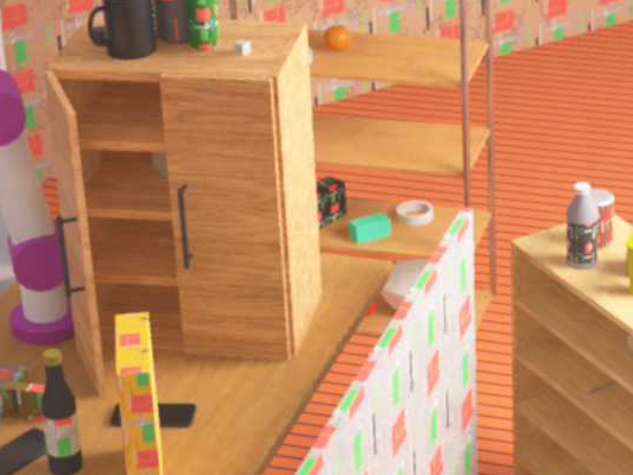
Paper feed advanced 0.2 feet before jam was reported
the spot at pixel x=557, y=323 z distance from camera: 15.4 feet.
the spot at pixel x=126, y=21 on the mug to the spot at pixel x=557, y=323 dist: 4 feet.
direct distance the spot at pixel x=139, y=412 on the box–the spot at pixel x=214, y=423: 1.1 feet.
